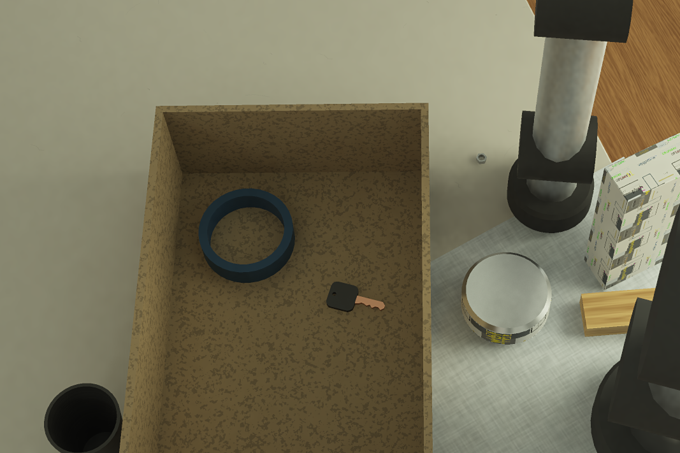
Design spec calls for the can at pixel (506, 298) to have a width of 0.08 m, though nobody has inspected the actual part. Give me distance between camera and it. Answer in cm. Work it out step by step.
Actual size: about 8.4 cm
Opposite edges: (461, 298), (550, 298)
Size in pixels = 550 - 461 = 89 px
Focal length: about 1350 px
Depth = focal length * actual size / size in pixels = 1350 * 8.4 / 89 = 127.4 cm
